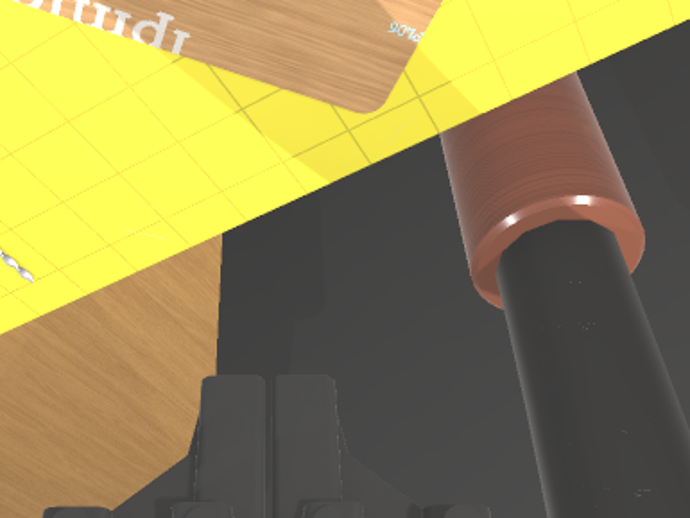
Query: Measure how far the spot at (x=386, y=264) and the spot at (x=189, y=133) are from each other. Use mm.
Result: ~441 mm.
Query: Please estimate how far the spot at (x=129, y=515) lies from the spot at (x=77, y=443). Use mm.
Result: ~1935 mm.
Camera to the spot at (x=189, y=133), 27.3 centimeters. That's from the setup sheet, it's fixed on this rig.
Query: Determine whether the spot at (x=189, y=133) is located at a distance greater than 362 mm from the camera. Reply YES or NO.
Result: NO.
